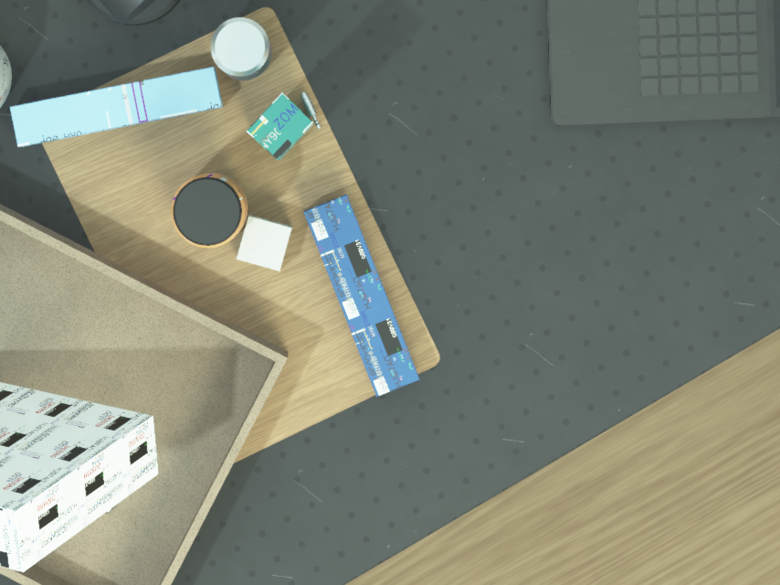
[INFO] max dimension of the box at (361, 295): 0.19 m.
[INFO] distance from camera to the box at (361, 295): 2.4 m.
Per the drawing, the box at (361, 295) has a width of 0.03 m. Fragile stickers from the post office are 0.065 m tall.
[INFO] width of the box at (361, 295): 0.03 m.
